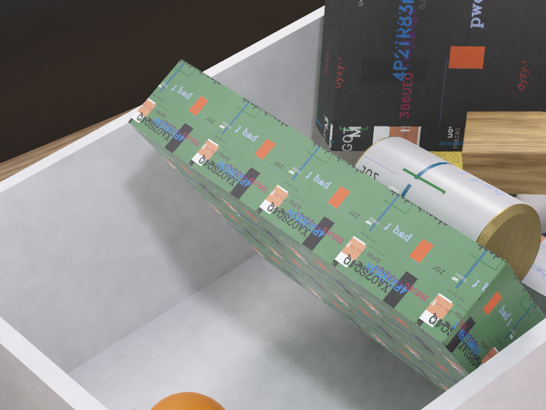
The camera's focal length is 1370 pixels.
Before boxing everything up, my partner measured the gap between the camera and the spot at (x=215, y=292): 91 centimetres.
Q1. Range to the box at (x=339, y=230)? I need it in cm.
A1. around 63.4 centimetres

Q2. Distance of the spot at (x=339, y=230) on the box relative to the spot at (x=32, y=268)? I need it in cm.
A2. around 26 centimetres

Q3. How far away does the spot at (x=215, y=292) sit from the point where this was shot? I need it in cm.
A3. 91 centimetres

